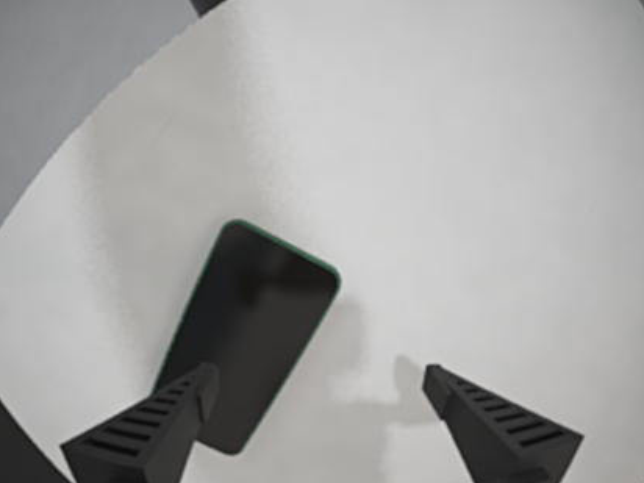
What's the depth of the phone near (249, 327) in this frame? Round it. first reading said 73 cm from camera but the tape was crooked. approx. 17 cm
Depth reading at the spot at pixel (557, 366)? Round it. approx. 20 cm
